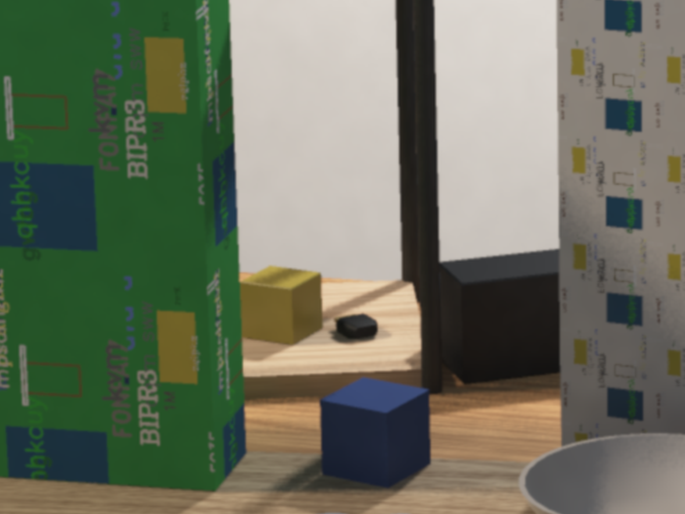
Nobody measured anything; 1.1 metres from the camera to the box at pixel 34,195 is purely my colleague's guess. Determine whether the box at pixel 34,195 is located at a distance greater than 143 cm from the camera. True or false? True.
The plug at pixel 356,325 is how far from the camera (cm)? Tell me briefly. I'd estimate 199 cm.
